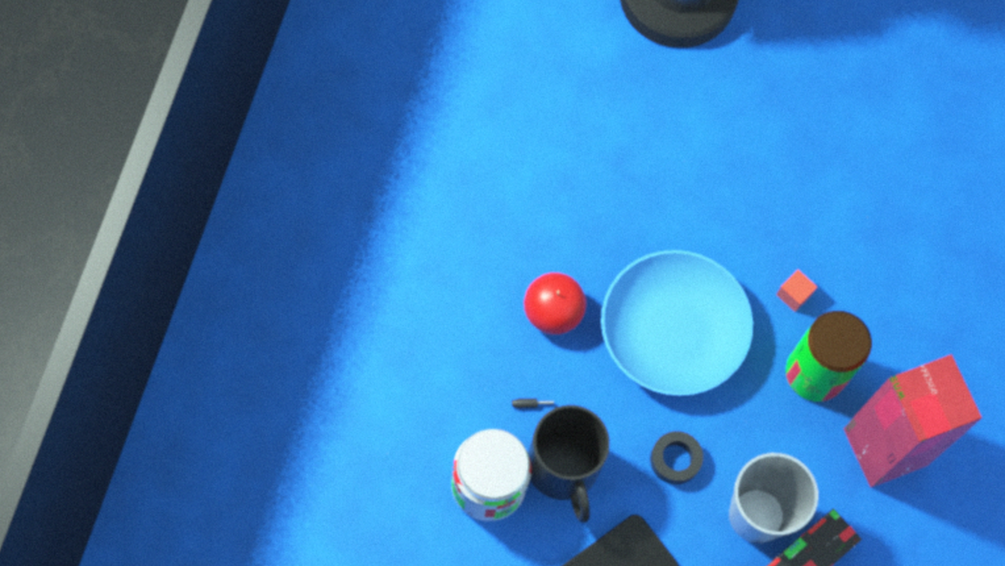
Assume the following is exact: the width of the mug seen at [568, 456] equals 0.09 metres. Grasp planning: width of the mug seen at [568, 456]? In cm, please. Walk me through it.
True size = 9.0 cm (from the question)
So the width is 9.0 cm.
